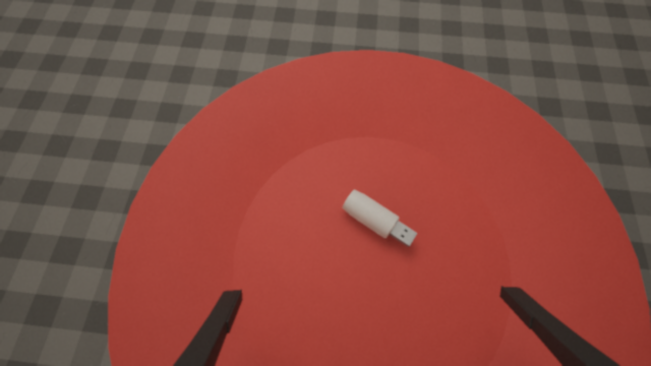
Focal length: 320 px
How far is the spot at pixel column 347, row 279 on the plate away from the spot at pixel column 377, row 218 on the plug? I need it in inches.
1.4 in.
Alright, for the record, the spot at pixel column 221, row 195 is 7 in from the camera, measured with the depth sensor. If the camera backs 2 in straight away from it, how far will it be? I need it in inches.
9 in.
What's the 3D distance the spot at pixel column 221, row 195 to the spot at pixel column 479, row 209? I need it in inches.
5.7 in.
